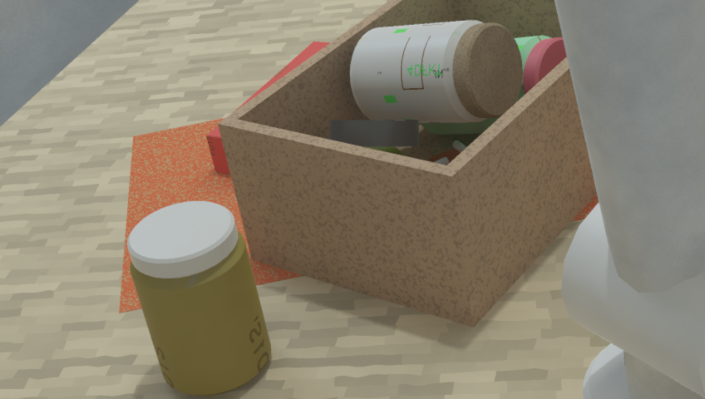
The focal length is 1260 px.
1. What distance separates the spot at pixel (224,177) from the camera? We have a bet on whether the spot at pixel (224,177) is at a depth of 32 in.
42.5 in, roughly.
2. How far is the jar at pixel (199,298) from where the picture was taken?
Around 31 in.
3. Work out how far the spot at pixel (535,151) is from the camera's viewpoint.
It's 34.2 in away.
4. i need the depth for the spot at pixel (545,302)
The depth is 33.9 in.
